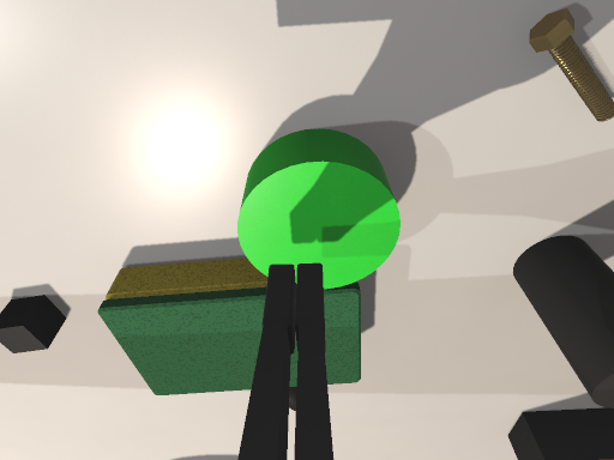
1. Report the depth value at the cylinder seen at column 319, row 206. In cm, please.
11 cm
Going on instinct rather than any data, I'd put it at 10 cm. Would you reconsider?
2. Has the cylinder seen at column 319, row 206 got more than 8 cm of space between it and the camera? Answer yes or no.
Yes
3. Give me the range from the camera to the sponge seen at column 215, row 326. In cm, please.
14 cm
